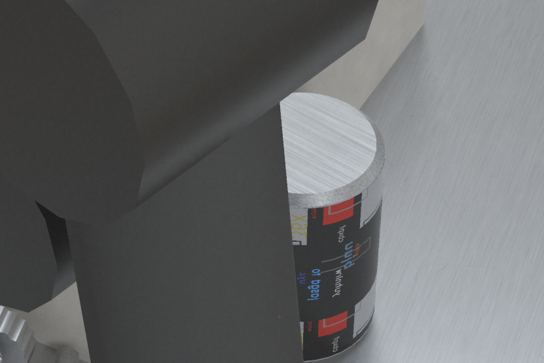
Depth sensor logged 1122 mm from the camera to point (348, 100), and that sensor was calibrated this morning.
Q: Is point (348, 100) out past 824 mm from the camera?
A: yes
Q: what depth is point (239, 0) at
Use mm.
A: roughly 444 mm
